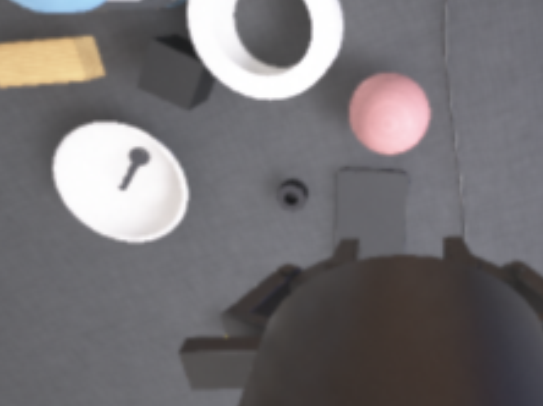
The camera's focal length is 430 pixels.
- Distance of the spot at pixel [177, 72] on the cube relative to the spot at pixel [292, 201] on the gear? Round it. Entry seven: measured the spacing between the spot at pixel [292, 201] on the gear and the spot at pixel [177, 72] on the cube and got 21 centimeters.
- 21 centimeters
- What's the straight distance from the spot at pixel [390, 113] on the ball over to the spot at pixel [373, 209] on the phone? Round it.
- 17 centimeters
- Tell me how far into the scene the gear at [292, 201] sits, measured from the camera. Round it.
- 60 centimeters
